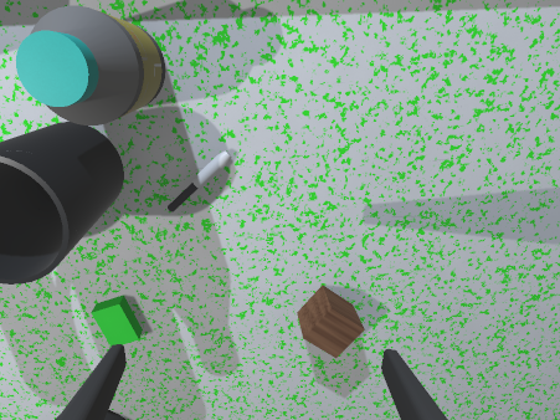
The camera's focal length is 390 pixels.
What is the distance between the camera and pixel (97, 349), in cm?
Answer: 34.3
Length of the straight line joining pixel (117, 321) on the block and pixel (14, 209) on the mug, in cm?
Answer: 12.6
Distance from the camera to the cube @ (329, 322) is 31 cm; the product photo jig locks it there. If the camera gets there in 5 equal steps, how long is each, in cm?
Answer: 6.2
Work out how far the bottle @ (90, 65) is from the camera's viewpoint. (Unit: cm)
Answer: 15.9
